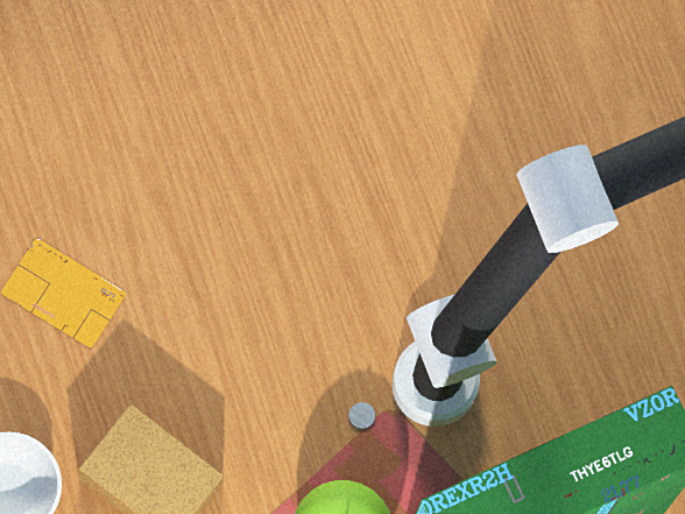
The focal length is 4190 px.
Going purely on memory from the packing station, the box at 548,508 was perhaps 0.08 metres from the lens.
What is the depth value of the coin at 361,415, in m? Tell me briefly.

3.34 m or so.

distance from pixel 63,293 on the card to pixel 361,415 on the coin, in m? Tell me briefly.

That's roughly 0.26 m.

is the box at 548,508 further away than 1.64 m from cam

yes

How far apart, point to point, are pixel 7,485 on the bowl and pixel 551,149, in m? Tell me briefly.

About 0.52 m.

